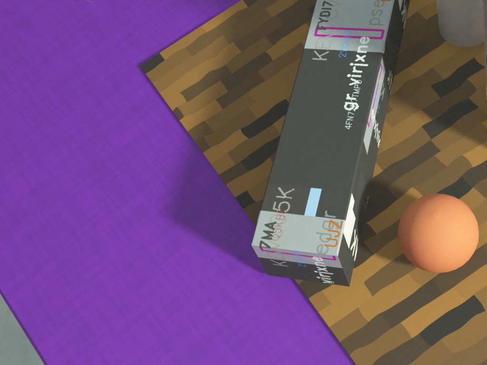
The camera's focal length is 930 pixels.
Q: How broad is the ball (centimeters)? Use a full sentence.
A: The width of the ball is 3.9 cm.
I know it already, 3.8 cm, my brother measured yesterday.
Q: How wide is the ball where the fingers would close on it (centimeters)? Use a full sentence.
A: The span of the ball from edge to edge is 3.8 cm.
